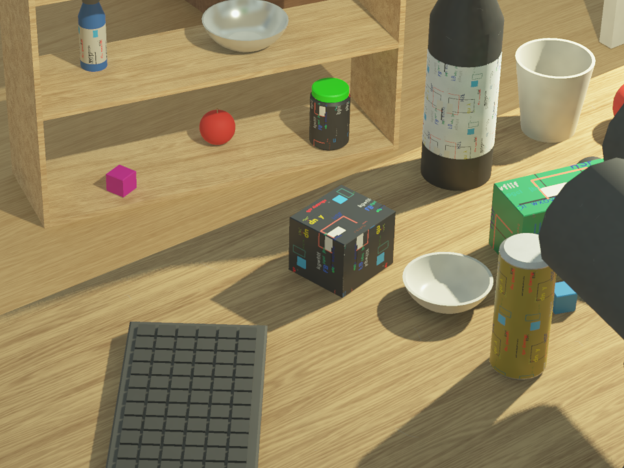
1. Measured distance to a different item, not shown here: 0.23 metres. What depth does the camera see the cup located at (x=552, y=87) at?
2.11 metres
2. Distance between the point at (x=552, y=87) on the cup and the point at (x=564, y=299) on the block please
0.3 metres
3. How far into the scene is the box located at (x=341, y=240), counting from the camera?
1.89 metres
